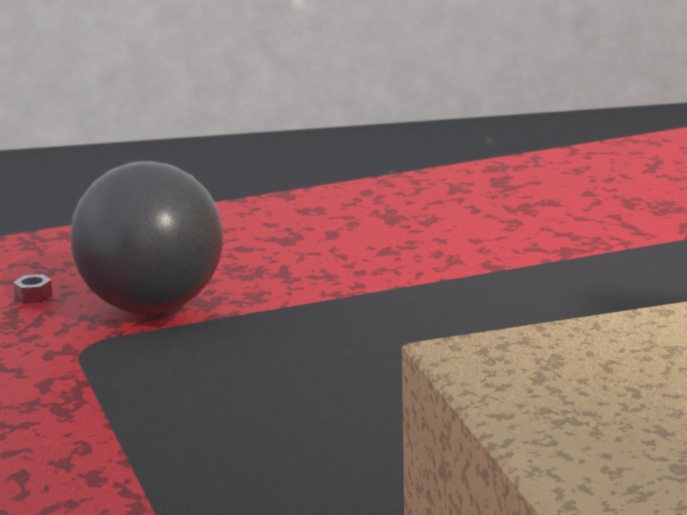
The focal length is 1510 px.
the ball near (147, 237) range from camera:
40.6 cm
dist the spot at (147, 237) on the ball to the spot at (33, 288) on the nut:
5.3 cm
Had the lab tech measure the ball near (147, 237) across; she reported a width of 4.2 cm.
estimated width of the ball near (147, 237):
4.2 cm
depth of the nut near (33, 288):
44 cm
